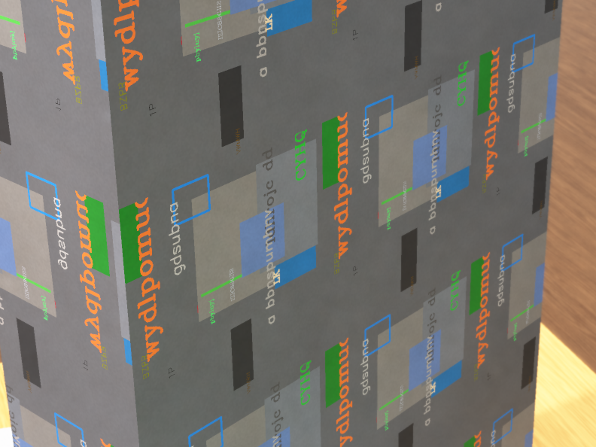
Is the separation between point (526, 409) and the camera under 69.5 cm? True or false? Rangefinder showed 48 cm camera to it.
True.
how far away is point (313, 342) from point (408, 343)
4.8 cm.
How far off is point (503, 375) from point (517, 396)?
1.7 cm.
